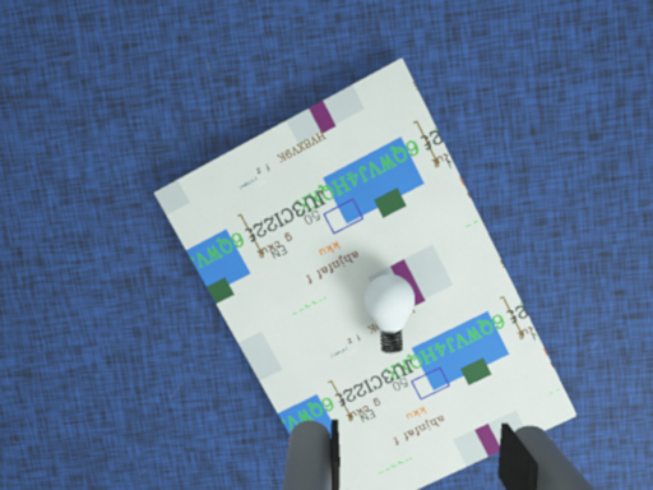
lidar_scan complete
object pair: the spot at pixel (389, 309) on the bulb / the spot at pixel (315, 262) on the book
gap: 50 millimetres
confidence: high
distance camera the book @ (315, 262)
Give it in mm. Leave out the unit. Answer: 294
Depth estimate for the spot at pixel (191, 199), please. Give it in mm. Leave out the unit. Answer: 291
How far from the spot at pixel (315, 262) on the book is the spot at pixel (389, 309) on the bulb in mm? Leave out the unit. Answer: 50
